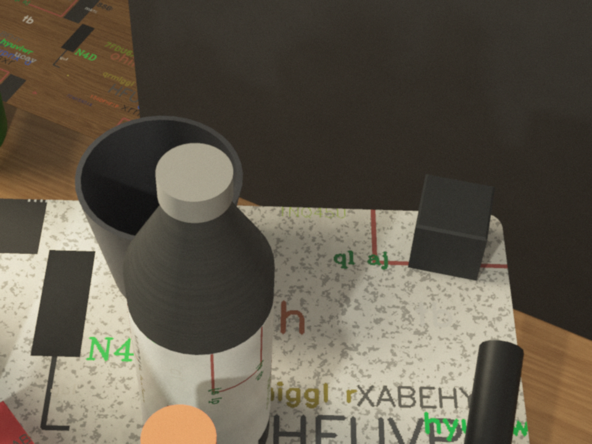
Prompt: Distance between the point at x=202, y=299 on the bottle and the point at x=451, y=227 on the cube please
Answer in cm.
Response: 21 centimeters

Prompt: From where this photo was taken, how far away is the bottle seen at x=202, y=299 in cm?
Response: 48 centimeters

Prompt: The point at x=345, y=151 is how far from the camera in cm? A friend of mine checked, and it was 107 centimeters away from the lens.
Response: 107 centimeters

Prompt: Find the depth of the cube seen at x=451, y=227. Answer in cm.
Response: 60 centimeters

